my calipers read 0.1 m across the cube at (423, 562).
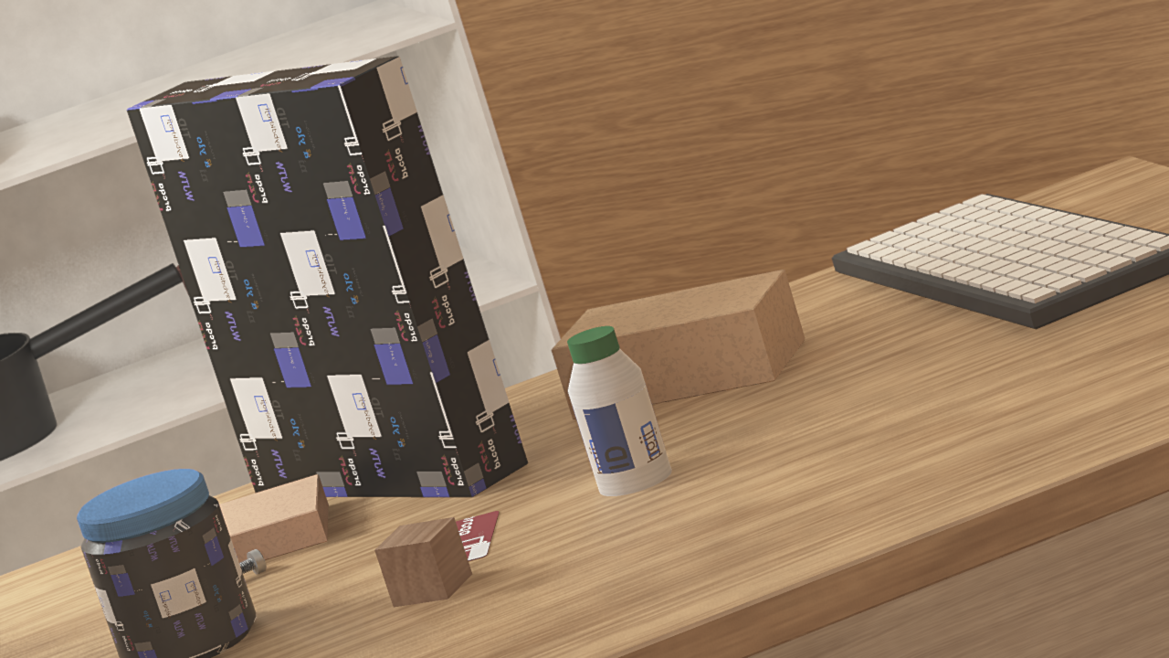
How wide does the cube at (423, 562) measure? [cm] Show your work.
Real size: about 10.0 cm (your figure)
No estimate is needed, so the answer is 10.0 cm.
